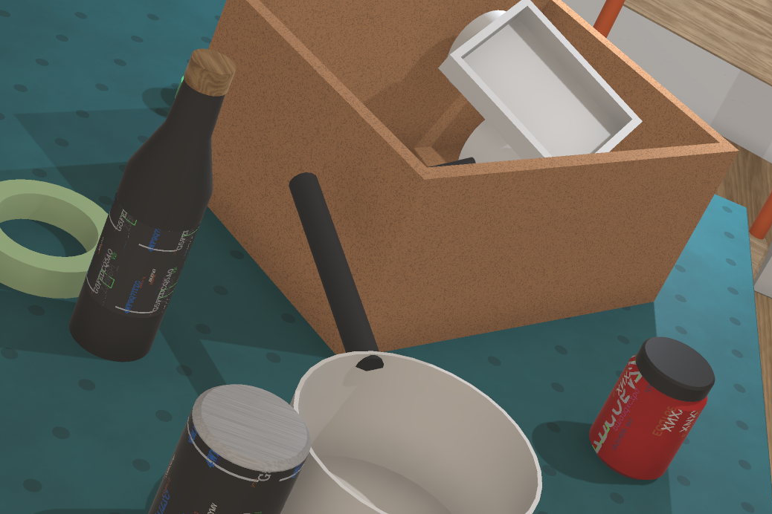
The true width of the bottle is 0.059 m.
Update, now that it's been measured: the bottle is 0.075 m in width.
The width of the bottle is 0.075 m.
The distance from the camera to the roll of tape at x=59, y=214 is 1.633 m.
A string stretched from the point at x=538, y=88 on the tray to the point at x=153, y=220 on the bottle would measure 0.579 m.
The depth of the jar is 1.618 m.
